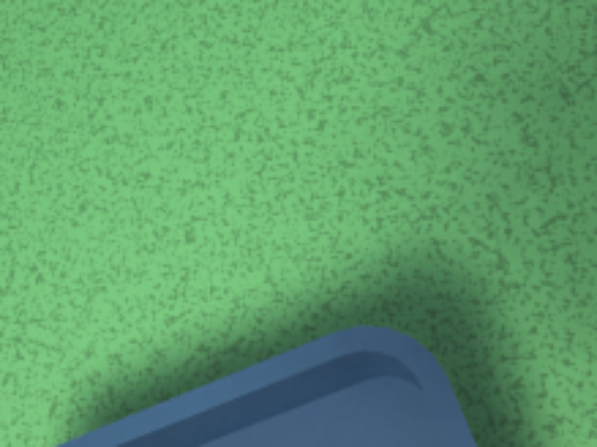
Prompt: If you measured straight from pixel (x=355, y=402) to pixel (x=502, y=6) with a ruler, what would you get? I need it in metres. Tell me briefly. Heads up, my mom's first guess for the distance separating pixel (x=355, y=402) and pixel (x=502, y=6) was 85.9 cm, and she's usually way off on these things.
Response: Around 0.174m, point to point.

